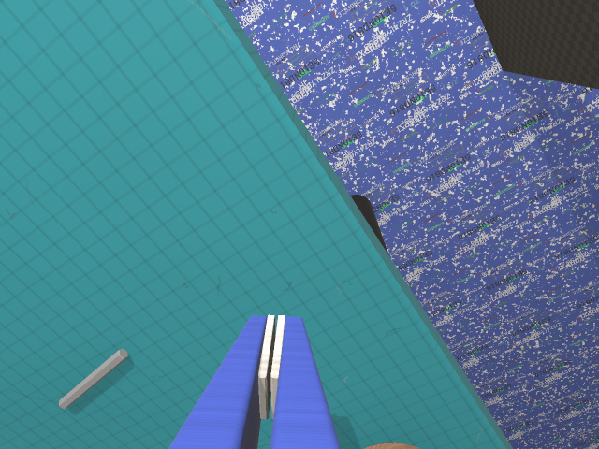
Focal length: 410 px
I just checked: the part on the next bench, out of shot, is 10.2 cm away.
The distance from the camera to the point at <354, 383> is 20.6 cm.
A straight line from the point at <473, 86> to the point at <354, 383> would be 95 cm long.
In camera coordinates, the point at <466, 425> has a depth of 21.6 cm.
